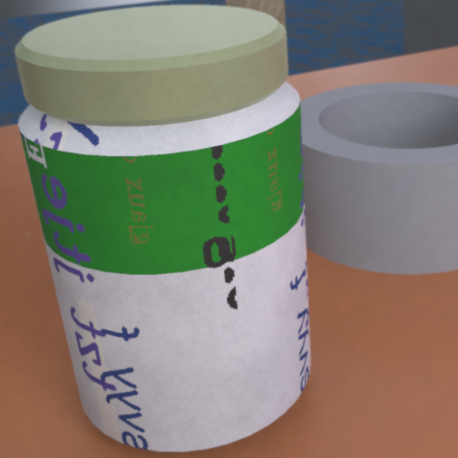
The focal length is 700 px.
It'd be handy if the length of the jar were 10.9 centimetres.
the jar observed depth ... 16.1 centimetres.
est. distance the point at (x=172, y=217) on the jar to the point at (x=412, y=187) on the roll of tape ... 12.5 centimetres.
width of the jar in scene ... 6.8 centimetres.
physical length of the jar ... 12.3 centimetres.
